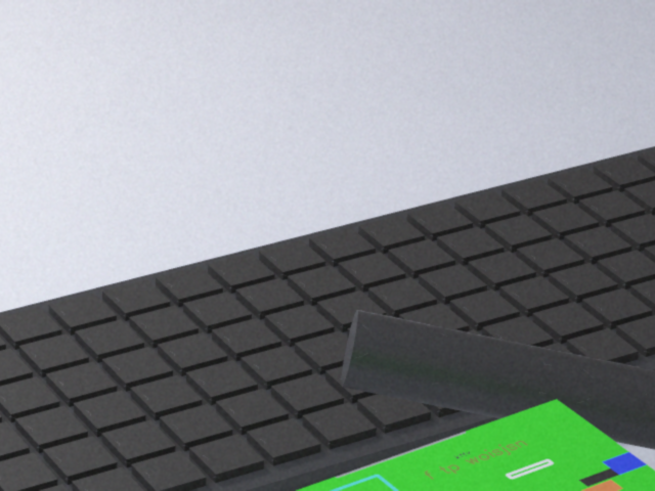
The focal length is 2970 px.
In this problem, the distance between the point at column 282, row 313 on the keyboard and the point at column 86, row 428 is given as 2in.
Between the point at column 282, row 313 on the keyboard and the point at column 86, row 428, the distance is 2in.
